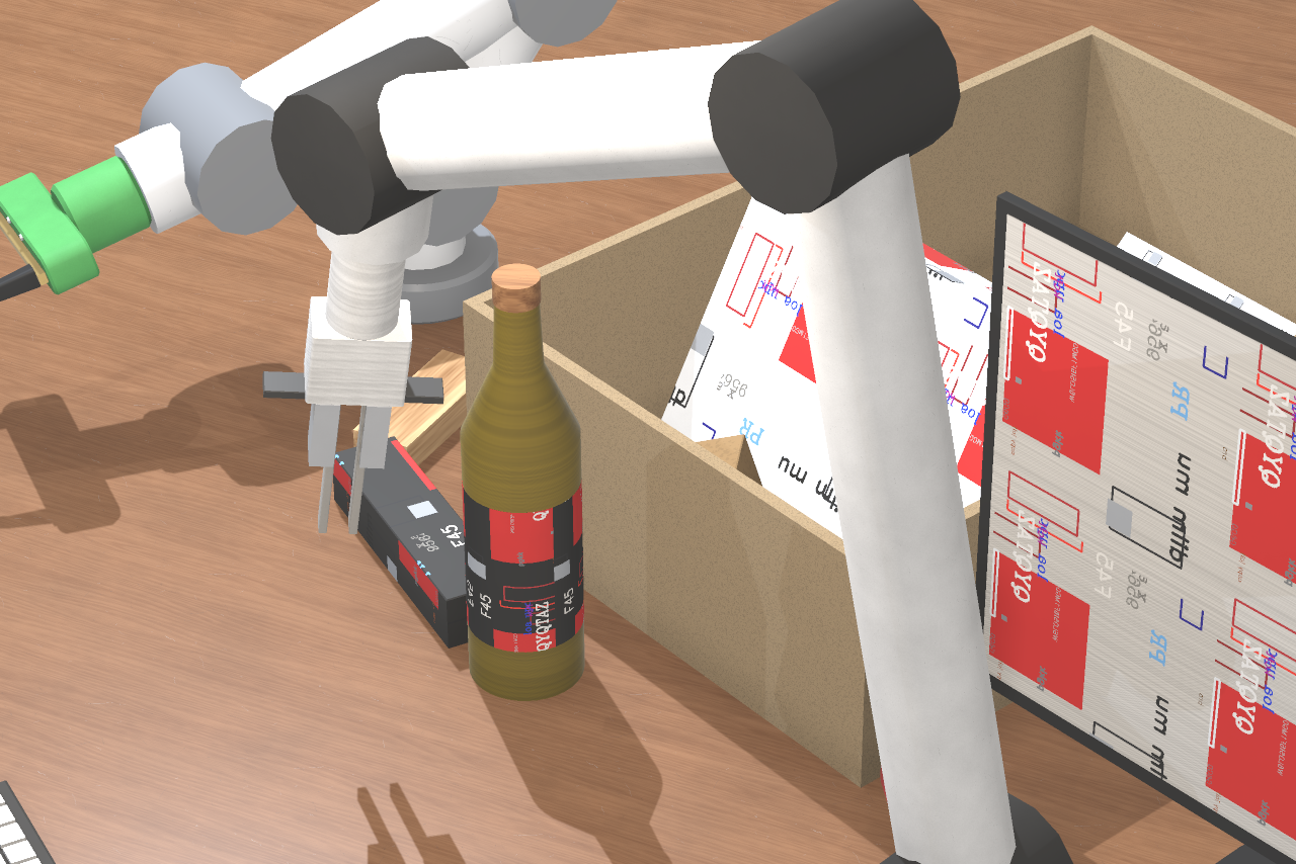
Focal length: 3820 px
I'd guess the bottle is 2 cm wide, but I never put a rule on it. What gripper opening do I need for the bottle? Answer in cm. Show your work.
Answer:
Distance from the camera: about 240.4 cm
Endpoints: (462, 483), (581, 481)
Size in the image = sqrt((581 - 462)^2 + (483 - 481)^2) = 119 px
Actual size = distance from the camera * size in the image / focal length = 240.4 * 119 / 3820 = 7.5 cm
